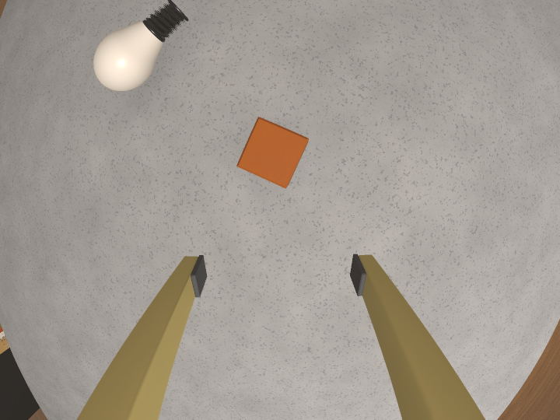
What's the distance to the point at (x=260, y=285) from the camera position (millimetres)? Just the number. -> 208
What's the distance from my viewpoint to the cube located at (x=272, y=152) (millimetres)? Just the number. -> 156
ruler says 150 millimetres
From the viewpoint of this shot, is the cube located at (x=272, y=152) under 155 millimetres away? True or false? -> True.
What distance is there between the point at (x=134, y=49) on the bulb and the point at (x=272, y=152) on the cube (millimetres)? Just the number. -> 119
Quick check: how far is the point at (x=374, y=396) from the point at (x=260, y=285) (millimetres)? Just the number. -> 168
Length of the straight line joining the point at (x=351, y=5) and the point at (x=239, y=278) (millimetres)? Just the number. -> 227
